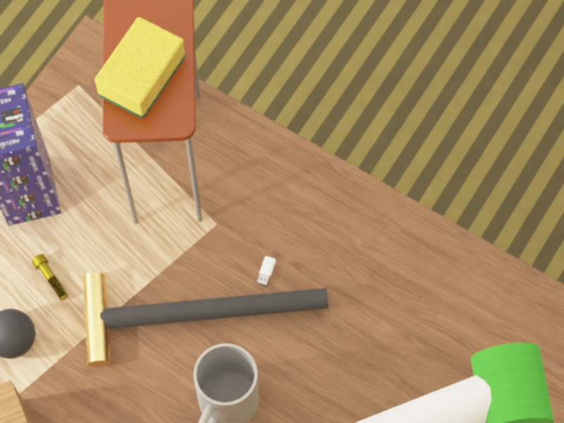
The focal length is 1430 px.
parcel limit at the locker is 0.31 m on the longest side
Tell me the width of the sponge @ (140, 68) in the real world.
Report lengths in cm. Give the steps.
Distance ≈ 150.3 cm
Edges: (115, 50), (165, 84)
Apparent span = sqrt((165 - 115)^2 + (84 - 50)^2) = 60 px
Physical span = distance * apparent span / focal length = 150.3 * 60 / 1430 = 6.3 cm
